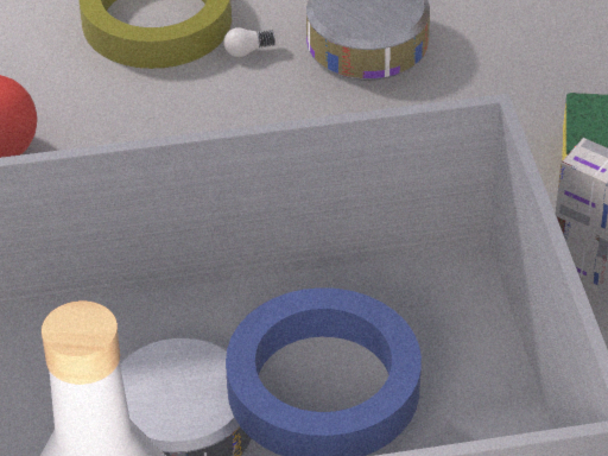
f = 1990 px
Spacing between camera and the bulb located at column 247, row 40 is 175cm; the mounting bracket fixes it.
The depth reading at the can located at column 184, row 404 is 141cm.
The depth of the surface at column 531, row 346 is 149cm.
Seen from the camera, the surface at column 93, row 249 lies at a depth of 152cm.
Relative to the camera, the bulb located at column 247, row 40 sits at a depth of 175cm.
